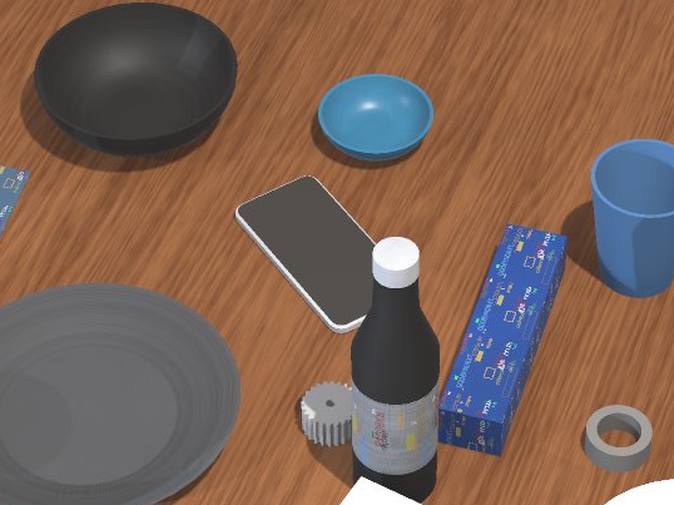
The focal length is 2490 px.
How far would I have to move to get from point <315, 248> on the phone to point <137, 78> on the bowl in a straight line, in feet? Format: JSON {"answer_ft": 0.8}
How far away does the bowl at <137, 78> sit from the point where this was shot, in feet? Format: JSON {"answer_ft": 6.8}
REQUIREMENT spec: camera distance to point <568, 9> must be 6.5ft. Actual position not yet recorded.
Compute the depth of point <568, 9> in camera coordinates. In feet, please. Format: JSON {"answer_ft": 7}
